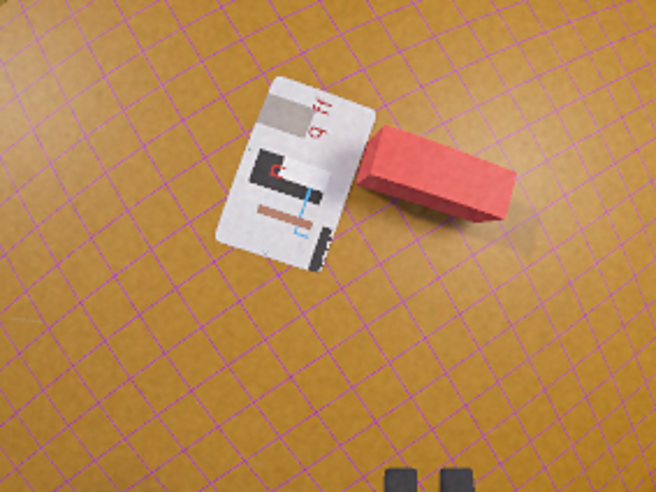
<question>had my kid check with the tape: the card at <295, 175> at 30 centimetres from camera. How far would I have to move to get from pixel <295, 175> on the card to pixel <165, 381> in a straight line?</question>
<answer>14.4 centimetres</answer>
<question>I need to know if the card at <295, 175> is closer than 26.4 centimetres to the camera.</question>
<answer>no</answer>
